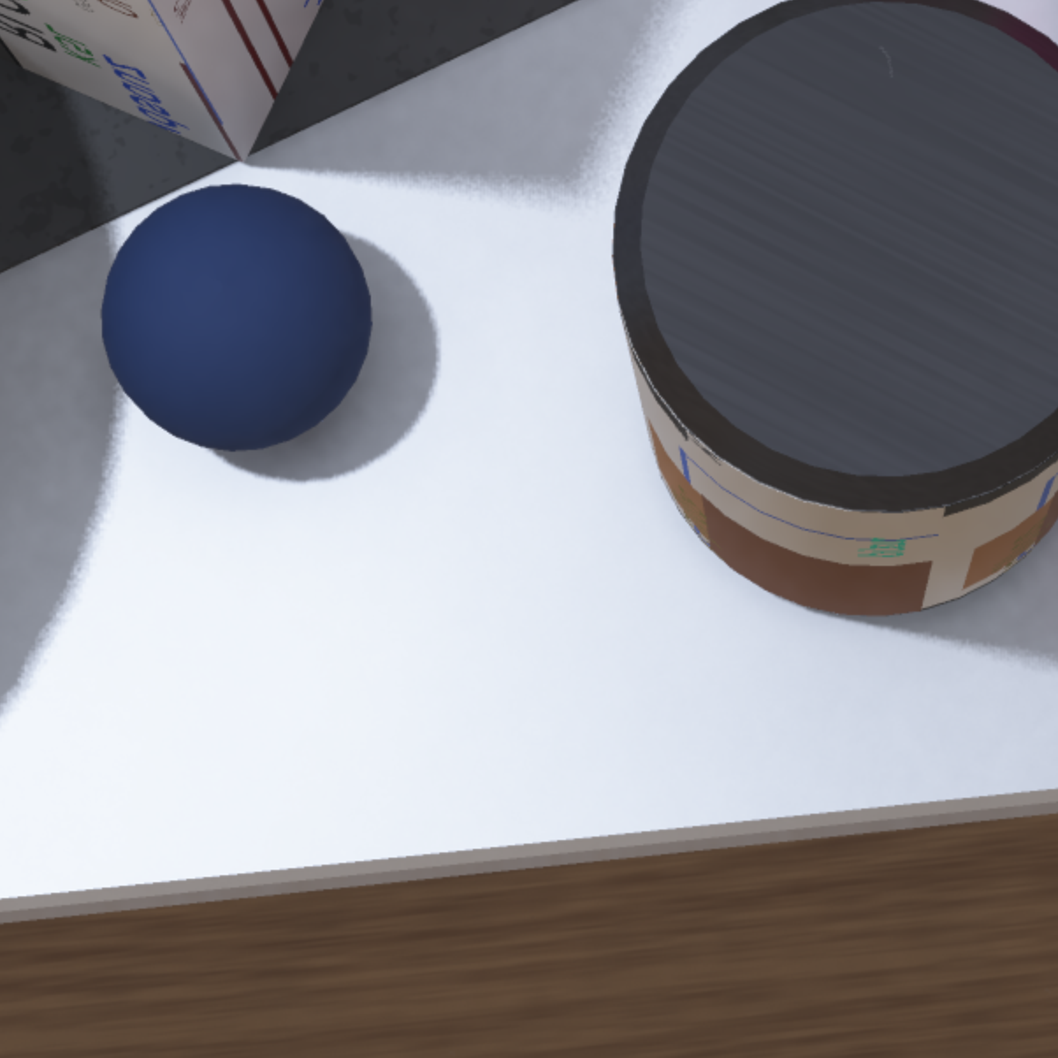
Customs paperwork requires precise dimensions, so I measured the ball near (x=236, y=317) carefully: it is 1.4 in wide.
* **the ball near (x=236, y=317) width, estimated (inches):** 1.4
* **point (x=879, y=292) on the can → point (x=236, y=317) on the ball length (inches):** 4
